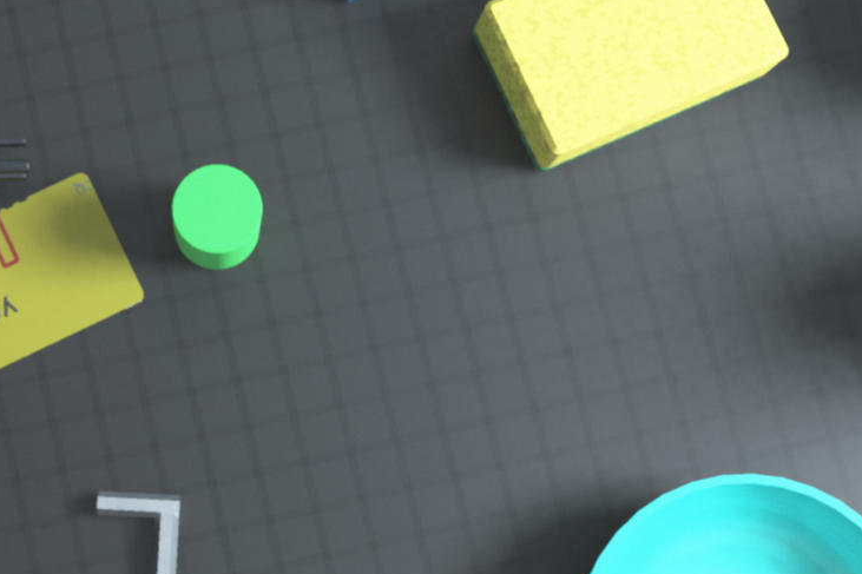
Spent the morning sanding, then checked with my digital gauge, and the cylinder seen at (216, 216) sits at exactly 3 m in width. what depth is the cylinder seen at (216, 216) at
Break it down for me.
3 m can't be right, so I'll go by the picture.
Actual size ≈ 3.0 cm
Endpoints: (173, 216), (260, 216)
Size in pixels = 260 − 173 = 87 px
Focal length ≈ 1810 px
Depth = focal length × actual size / size in pixels = 1810 × 3.0 / 87 = 62.4 cm
